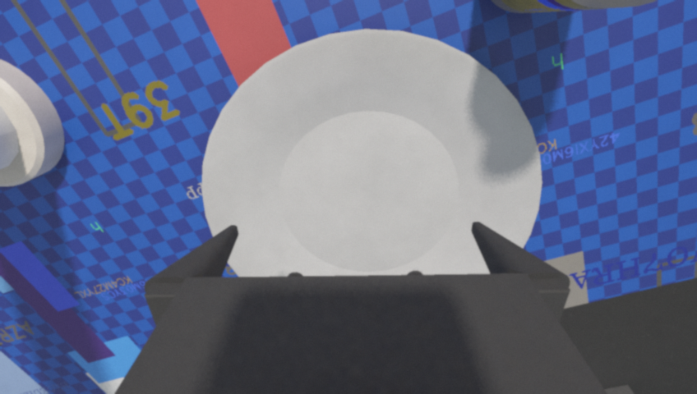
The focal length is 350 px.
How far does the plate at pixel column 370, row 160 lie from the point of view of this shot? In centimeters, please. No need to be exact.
approx. 25 centimeters
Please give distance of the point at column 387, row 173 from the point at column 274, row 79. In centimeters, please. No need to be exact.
approx. 10 centimeters
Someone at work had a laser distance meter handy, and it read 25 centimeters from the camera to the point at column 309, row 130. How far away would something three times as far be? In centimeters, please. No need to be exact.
75 centimeters
